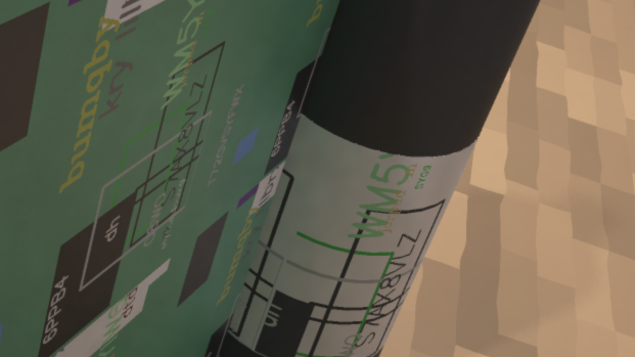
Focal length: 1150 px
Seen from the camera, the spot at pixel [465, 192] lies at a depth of 69.9 centimeters.
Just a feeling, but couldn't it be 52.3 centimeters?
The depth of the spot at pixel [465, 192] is 69.9 centimeters.
